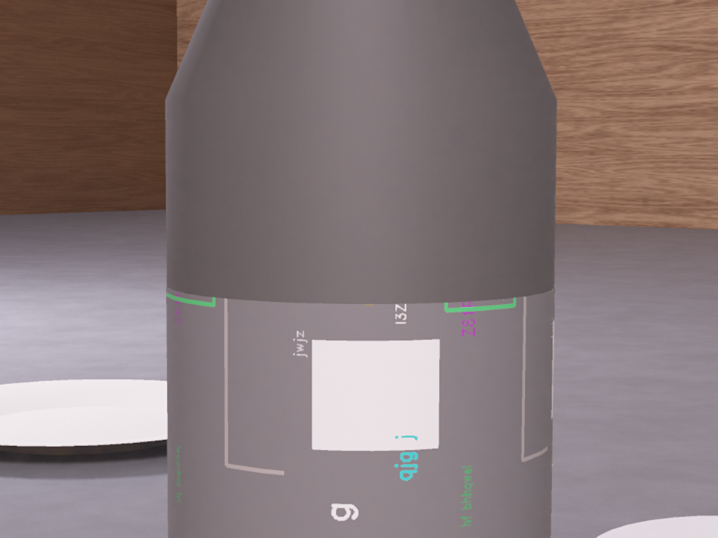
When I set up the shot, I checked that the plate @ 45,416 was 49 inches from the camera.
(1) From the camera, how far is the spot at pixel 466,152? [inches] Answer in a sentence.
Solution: The camera is 13 inches from the spot at pixel 466,152.
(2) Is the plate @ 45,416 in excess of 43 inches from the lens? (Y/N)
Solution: Y.
